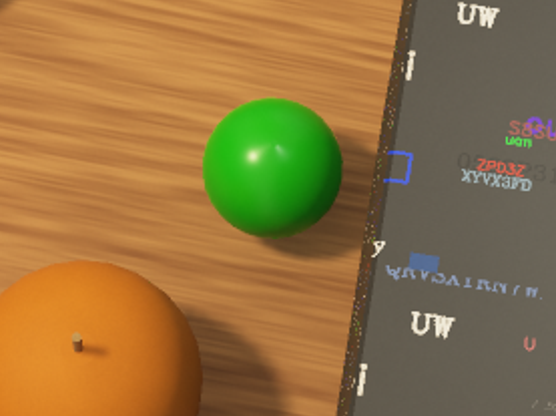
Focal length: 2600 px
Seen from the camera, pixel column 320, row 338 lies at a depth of 74.1 centimeters.
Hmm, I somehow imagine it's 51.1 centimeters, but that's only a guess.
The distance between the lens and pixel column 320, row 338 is 74.1 centimeters.
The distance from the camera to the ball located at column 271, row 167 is 71.7 centimeters.
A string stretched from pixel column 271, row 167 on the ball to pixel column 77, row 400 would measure 9 centimeters.
